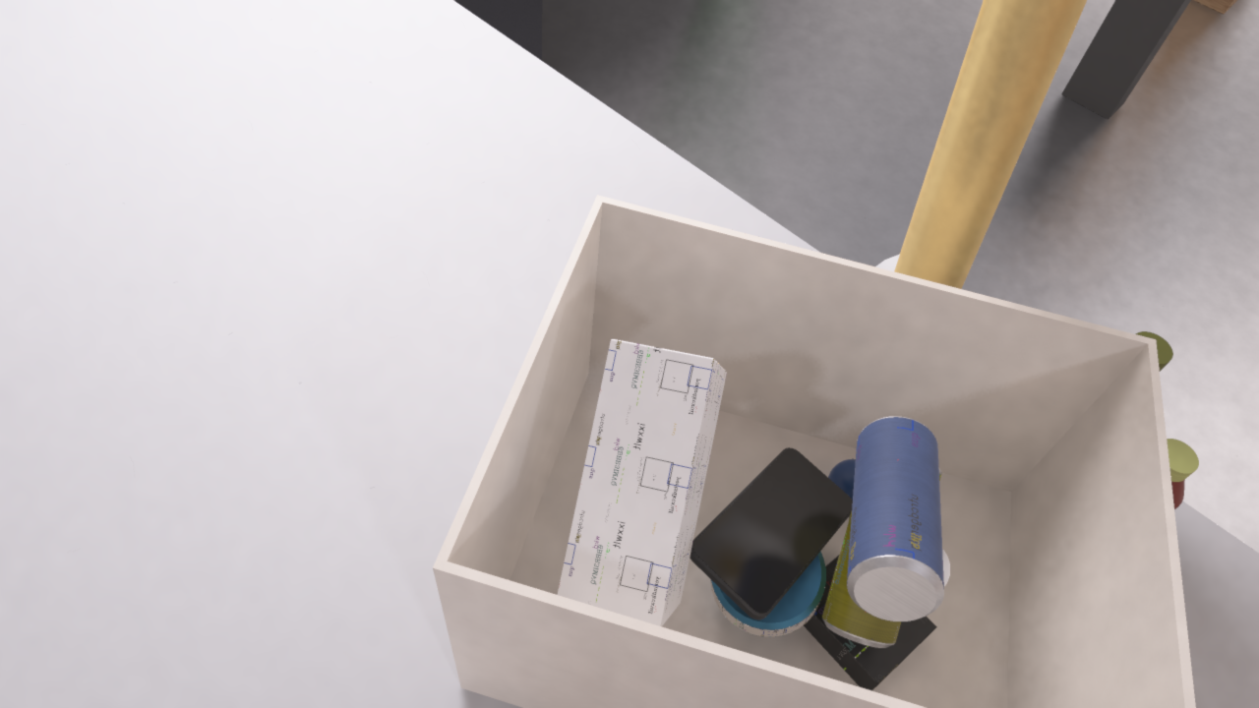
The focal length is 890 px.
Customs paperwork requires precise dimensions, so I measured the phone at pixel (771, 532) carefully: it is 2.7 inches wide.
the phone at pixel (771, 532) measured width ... 2.7 inches
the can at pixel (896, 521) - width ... 2 inches
